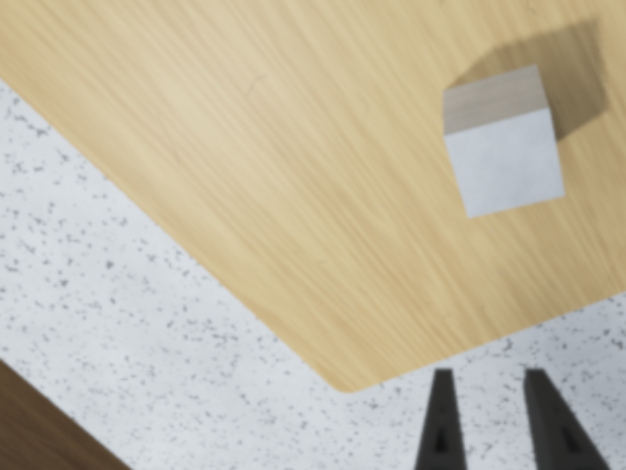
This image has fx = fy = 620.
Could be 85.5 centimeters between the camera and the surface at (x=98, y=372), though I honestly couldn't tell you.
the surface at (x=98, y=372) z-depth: 43.2 centimeters
